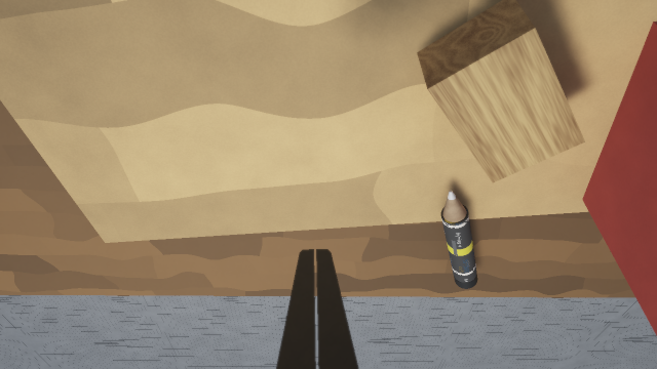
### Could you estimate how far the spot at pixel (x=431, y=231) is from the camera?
27.9 centimeters

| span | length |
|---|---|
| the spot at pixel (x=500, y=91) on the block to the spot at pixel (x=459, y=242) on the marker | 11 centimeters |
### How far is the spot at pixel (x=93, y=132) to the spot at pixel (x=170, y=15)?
7.6 centimeters

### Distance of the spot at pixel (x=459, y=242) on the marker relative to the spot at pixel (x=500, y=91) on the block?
11 centimeters

